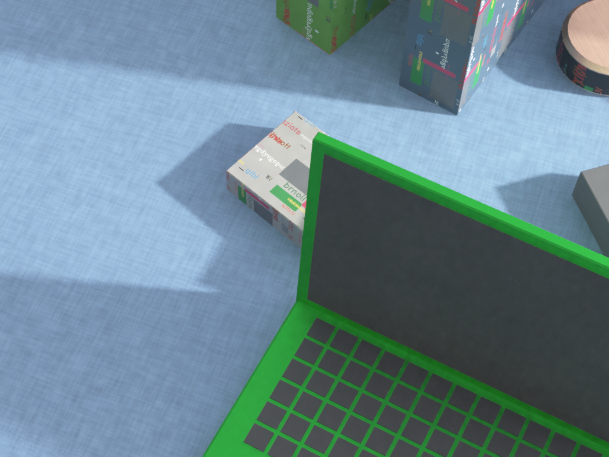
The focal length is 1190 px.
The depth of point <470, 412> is 84.7 centimeters.
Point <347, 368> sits 86.2 centimeters from the camera.
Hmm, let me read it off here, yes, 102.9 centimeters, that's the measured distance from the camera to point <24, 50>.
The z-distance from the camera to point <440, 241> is 75.6 centimeters.
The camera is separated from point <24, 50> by 102.9 centimeters.
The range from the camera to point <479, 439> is 83.5 centimeters.
